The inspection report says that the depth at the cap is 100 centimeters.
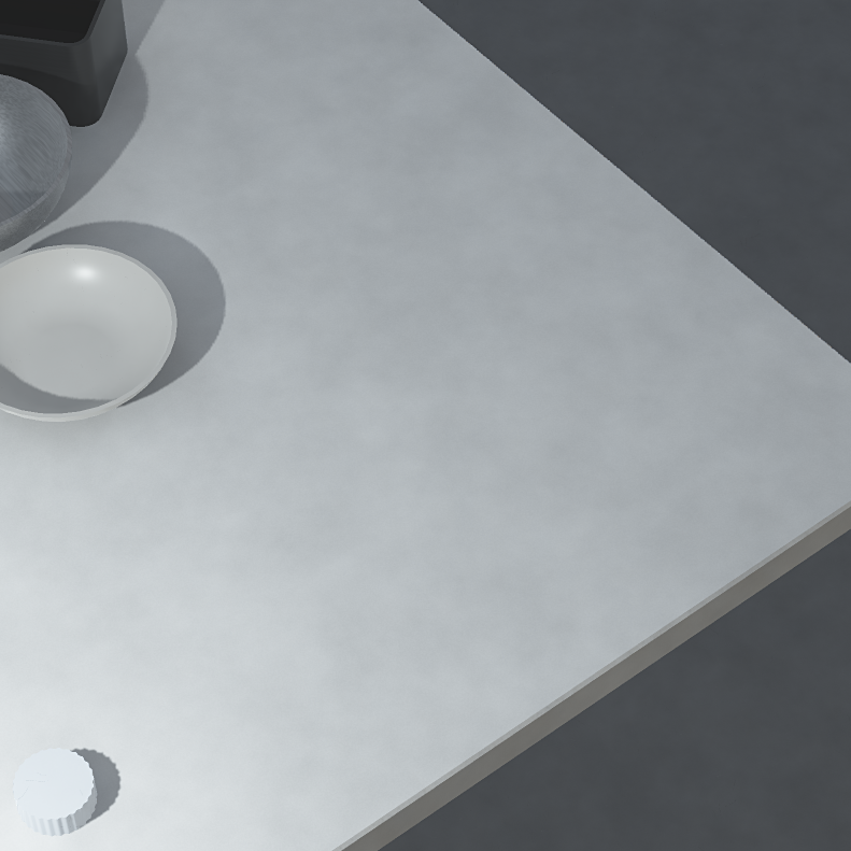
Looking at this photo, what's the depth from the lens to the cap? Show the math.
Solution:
Distance from the camera ≈ 100.0 cm (given)
So the depth is 100.0 cm.
